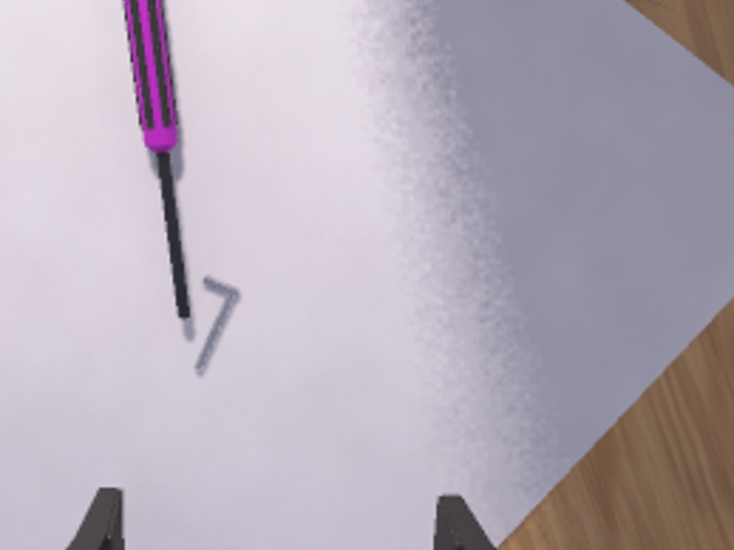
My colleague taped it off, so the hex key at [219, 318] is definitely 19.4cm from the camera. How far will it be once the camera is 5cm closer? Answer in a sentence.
That would be 14.4cm.

